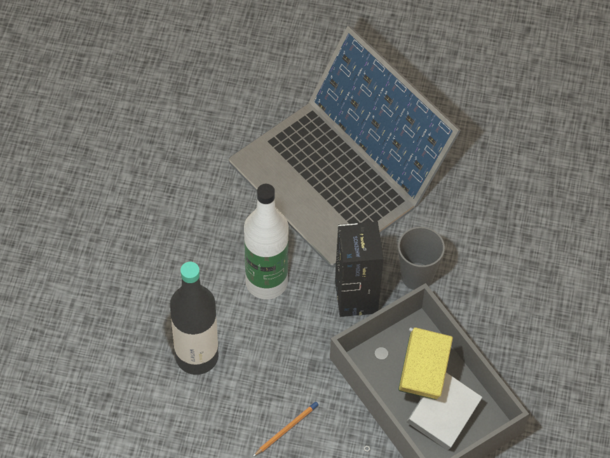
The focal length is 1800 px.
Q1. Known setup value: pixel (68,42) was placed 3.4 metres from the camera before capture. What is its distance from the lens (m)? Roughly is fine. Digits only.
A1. 3.4

